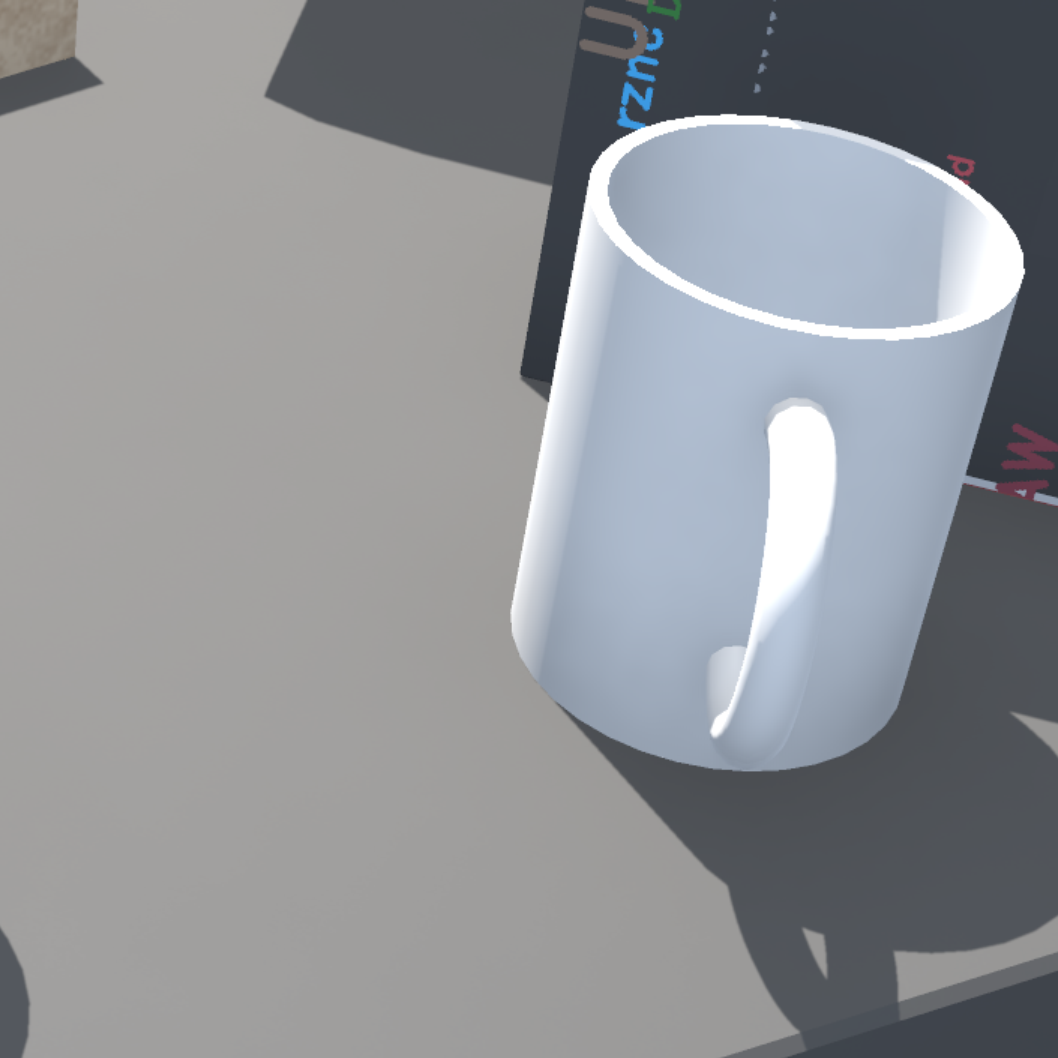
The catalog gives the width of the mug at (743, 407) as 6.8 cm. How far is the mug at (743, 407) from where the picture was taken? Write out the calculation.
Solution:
True size: about 6.8 cm (given)
Edge pixels: (549, 403), (961, 485)
Size in pixels = sqrt((961 - 549)^2 + (485 - 403)^2) = 420 px
Focal length: about 2750 px
Depth = focal length * true size / size in pixels = 2750 * 6.8 / 420 = 44.5 cm
